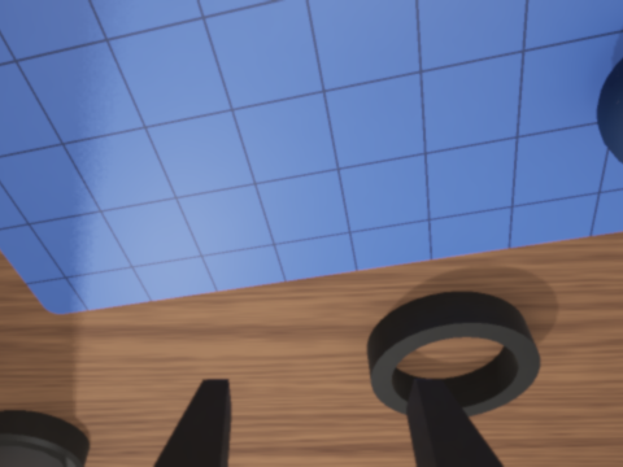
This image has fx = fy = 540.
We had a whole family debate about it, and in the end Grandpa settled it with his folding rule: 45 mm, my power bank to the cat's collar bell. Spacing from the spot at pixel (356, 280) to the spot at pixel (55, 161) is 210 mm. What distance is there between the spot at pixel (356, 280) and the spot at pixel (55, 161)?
210 mm

